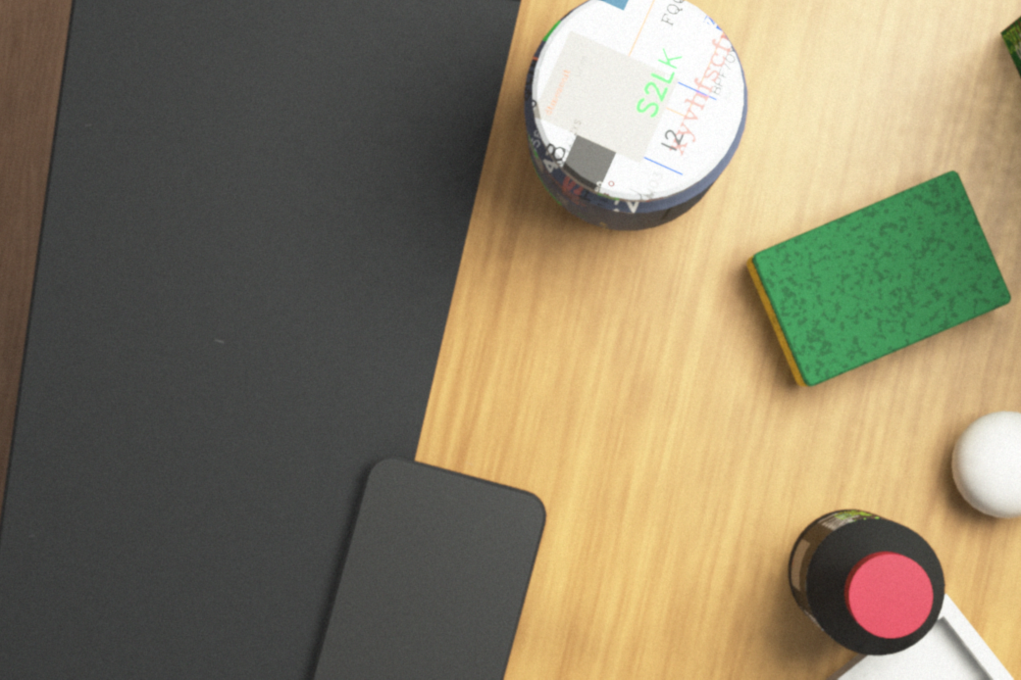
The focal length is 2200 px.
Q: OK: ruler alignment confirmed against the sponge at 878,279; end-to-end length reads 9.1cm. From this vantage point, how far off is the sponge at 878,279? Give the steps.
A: Real span = 9.1 cm (as stated)
Opposite edges: (772, 324), (984, 235)
Span in the image = sqrt((984 - 772)**2 + (324 - 235)**2) = 230 px
Depth = focal length * real span / span in the image = 2200 * 9.1 / 230 = 87.0 cm
